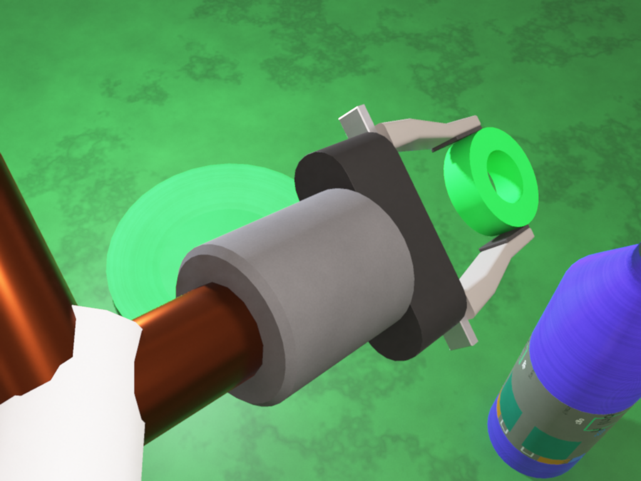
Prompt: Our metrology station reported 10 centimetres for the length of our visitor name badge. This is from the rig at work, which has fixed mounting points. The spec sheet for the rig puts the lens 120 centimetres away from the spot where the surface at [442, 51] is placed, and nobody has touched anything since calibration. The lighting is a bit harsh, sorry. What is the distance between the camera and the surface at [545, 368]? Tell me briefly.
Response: 63.7 centimetres from the camera.

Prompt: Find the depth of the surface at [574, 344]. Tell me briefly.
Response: 57.8 centimetres from the camera.

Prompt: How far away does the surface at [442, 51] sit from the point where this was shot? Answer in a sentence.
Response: The depth is 120 centimetres.

